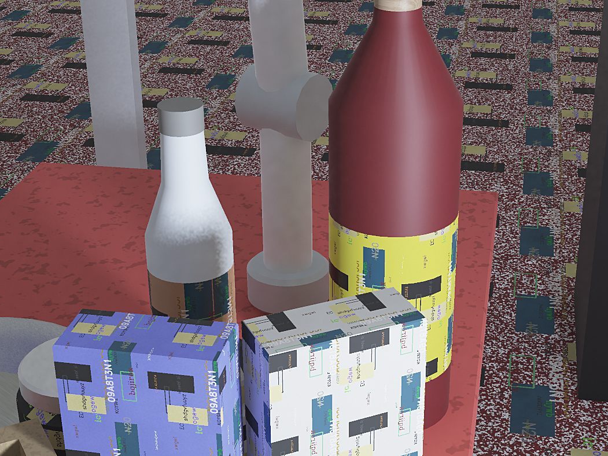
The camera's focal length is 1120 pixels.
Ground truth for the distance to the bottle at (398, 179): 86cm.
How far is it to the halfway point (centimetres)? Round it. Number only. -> 43
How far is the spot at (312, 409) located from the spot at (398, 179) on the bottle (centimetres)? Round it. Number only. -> 23
